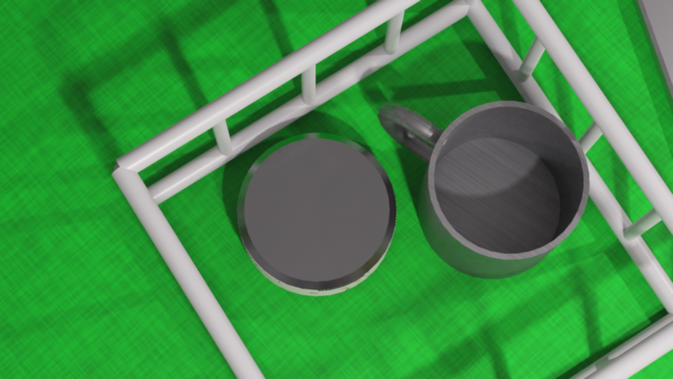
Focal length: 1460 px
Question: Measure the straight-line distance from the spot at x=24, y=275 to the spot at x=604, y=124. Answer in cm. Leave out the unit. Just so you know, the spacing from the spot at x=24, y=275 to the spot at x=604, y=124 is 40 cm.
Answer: 40

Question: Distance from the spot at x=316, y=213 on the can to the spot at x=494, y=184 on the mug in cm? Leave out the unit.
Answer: 13

